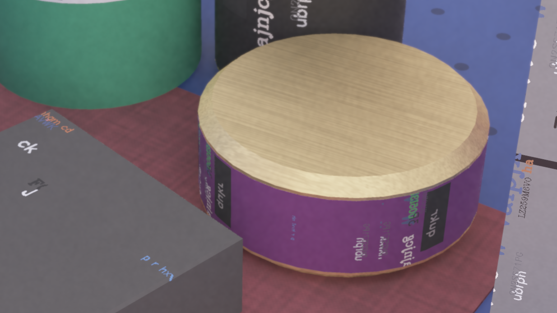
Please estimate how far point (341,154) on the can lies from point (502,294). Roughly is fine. 4 inches
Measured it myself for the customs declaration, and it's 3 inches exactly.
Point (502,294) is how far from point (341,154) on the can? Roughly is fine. 3 inches
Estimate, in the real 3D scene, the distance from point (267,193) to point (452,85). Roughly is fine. 2 inches
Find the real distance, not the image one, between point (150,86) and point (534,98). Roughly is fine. 6 inches
